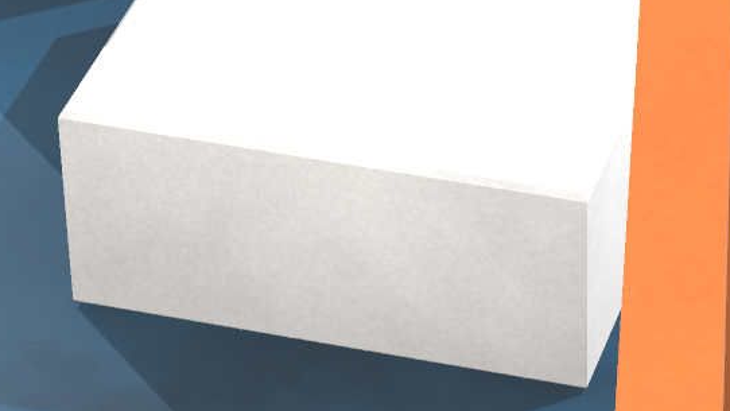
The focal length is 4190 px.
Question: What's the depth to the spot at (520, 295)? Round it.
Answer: about 21 inches

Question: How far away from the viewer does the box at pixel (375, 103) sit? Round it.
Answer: about 21 inches

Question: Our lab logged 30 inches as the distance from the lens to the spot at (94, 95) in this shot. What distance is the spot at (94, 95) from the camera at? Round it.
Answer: 30 inches

